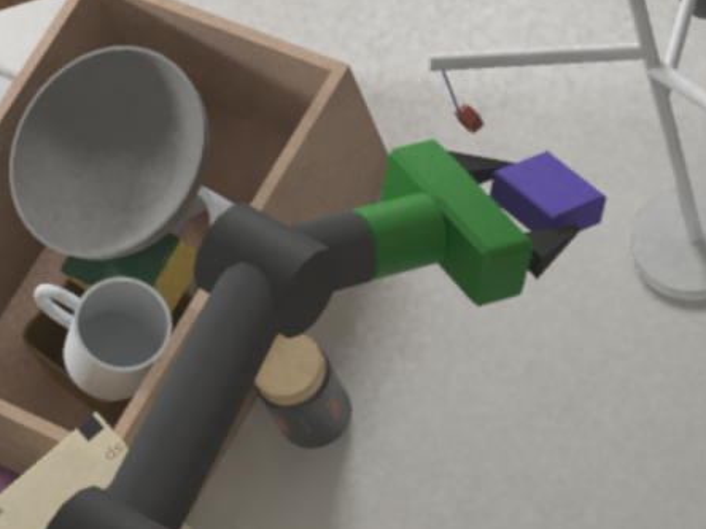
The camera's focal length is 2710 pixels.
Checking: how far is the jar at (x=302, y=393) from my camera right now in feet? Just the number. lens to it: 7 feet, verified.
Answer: 7
